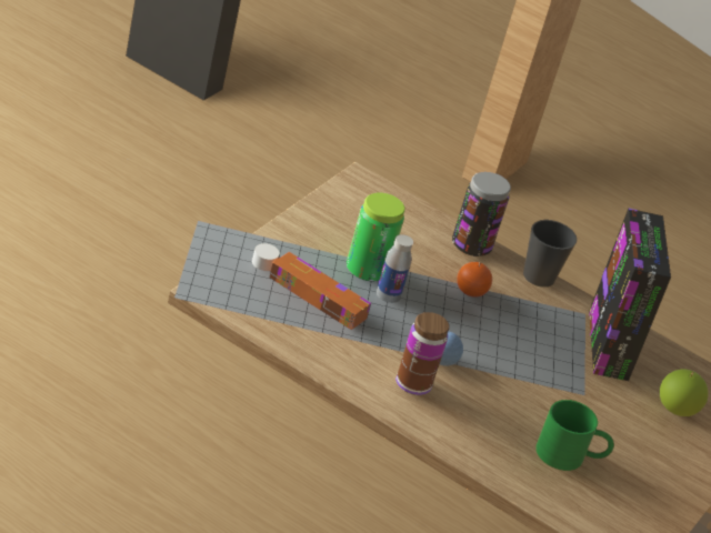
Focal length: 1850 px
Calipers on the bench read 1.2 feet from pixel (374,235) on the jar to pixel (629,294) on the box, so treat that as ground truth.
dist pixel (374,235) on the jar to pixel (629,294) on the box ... 1.2 feet.
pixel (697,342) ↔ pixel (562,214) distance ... 1.4 feet.
